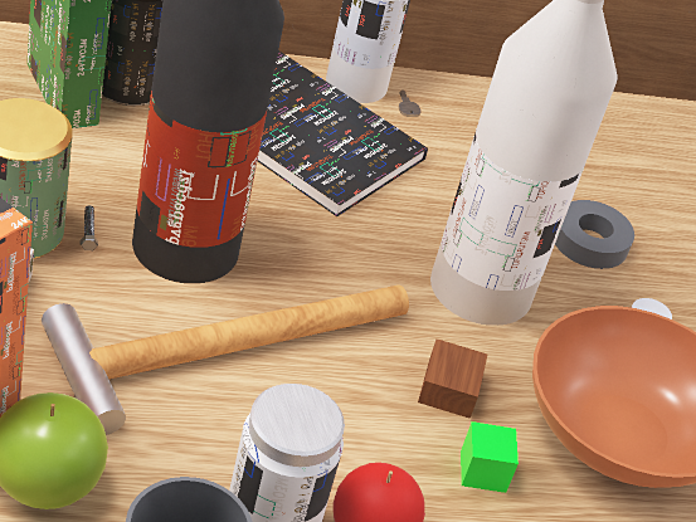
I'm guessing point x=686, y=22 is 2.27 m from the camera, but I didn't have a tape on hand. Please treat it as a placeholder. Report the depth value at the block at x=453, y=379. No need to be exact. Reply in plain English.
Seen from the camera, the block at x=453, y=379 lies at a depth of 1.16 m.
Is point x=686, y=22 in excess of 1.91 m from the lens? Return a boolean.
False
